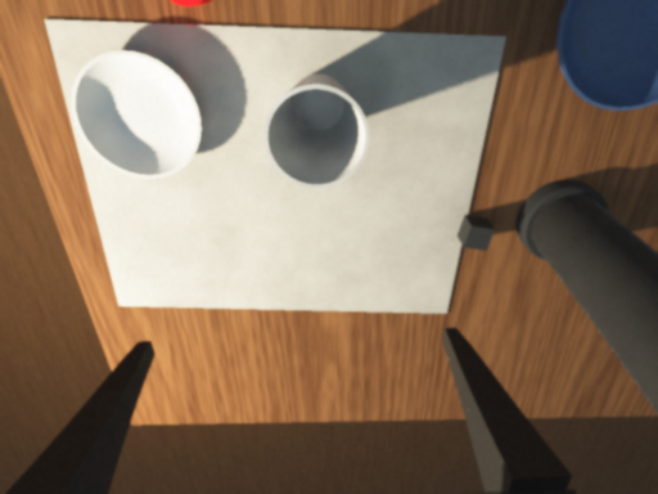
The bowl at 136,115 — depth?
Around 42.6 cm
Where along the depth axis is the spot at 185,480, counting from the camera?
Around 229.6 cm
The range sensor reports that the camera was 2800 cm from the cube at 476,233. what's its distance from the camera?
Roughly 46.8 cm. The 2800 cm figure must have the wrong number or unit.
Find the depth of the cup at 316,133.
Around 42.8 cm
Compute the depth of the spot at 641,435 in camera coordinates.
Around 212.7 cm
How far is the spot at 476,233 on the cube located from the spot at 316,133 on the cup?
Around 19.7 cm
